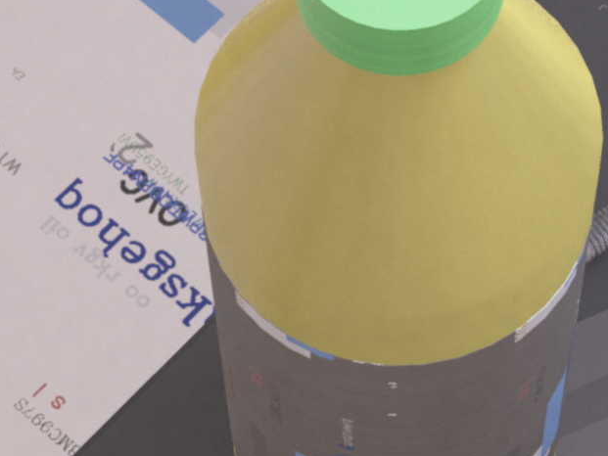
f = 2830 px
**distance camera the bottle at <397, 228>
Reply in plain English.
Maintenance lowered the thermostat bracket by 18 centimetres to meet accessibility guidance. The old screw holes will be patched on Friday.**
The depth is 41.9 centimetres.

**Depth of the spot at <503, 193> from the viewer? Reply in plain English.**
About 42.1 centimetres.

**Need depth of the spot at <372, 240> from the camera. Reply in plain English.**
About 42.1 centimetres from the camera.

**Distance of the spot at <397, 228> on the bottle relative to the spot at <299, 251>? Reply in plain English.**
About 1.7 centimetres apart.

